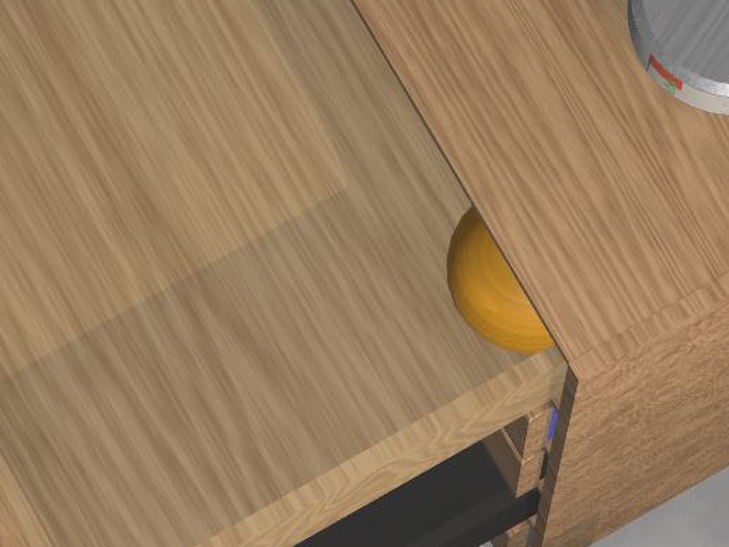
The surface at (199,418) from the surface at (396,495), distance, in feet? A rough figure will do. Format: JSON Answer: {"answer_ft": 1}
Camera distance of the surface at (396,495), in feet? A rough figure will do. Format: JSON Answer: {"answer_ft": 7}
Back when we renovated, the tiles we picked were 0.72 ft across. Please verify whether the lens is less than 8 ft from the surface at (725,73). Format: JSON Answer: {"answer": true}
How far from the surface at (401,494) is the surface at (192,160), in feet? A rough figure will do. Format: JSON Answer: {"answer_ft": 1}
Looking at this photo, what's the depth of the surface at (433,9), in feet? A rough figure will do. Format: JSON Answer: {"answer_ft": 5}
